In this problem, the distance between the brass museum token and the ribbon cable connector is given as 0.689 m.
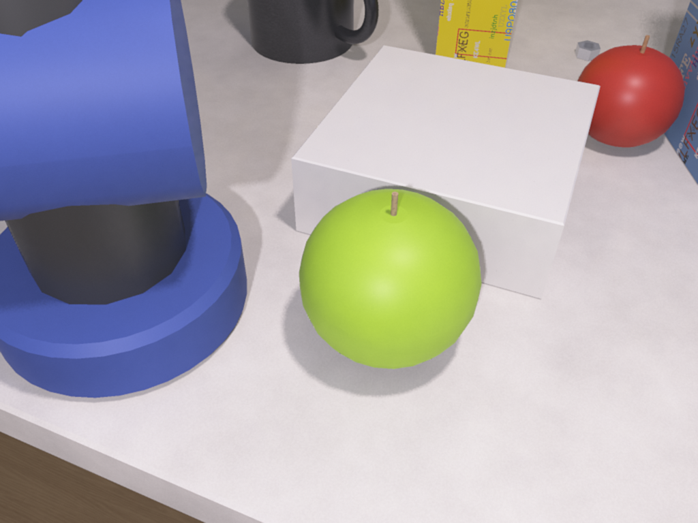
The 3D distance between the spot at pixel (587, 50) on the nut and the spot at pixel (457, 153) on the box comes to 0.239 m.
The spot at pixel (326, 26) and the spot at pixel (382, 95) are 0.145 m apart.
